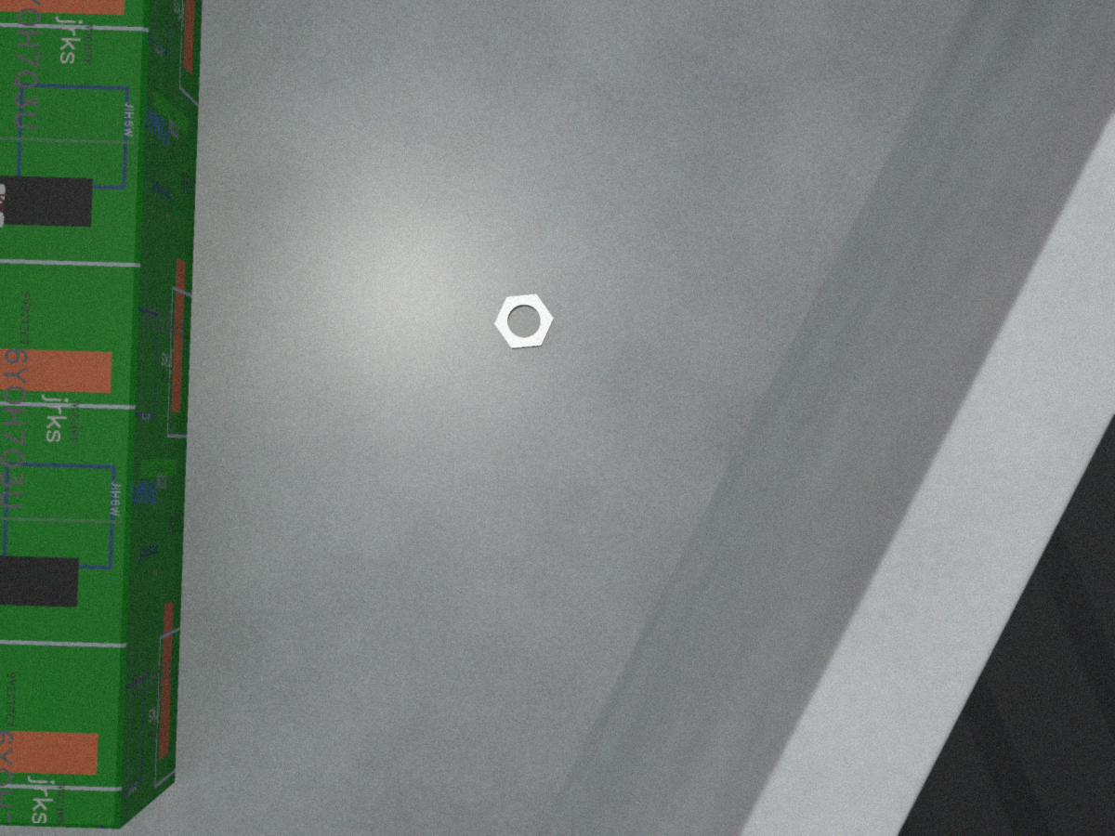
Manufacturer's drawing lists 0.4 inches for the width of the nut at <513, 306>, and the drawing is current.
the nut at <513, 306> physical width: 0.4 inches
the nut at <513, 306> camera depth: 11.4 inches
